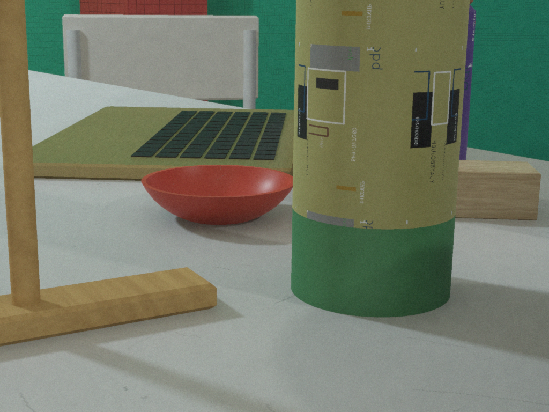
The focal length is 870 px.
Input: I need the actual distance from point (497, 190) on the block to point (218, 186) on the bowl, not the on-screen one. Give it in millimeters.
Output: 181 millimeters.
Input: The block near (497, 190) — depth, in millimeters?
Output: 545 millimeters.
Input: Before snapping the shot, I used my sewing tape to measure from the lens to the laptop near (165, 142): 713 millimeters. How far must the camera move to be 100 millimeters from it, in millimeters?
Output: 613 millimeters.
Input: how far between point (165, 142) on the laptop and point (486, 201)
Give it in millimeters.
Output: 289 millimeters.
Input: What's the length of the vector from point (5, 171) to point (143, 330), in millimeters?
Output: 83 millimeters.
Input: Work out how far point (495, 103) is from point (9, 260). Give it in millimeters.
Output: 3840 millimeters.
